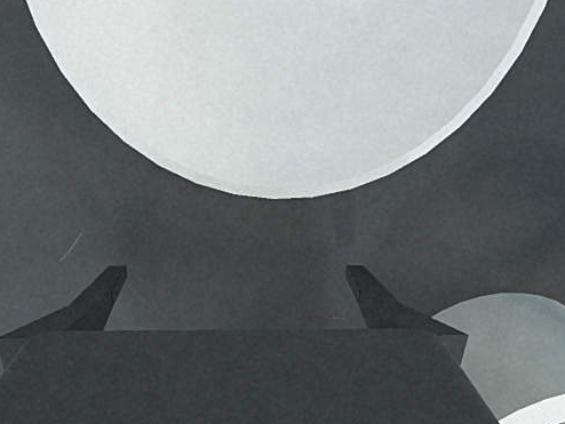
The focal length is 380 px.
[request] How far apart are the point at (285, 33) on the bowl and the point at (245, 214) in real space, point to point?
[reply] 2.6 inches.
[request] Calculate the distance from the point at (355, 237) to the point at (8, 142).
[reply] 5.2 inches.
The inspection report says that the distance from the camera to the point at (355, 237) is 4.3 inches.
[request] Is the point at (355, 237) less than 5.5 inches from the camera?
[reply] Yes.
